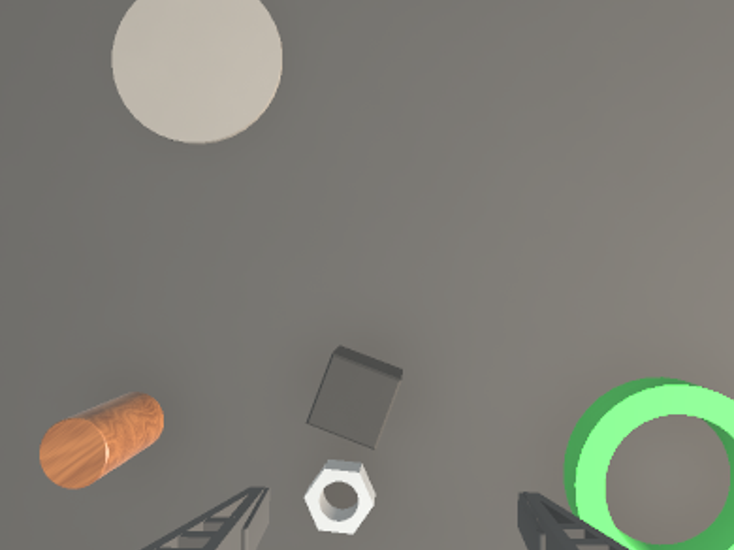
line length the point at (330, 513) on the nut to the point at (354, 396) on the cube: 0.07 meters
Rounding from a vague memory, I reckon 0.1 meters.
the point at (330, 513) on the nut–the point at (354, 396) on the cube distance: 0.07 meters
